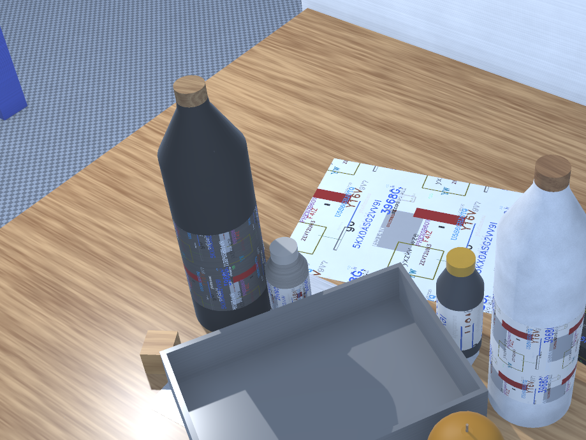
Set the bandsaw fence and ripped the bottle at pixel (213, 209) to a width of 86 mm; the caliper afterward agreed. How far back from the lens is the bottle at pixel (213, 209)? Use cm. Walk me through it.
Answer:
Physical span ~ 8.6 cm, as given
Edge pixels: (170, 210), (254, 190)
Span in the image = sqrt((254 - 170)**2 + (210 - 190)**2) = 86 px
Focal length ~ 960 px
Distance = focal length * physical span / span in the image = 960 * 8.6 / 86 = 96.0 cm
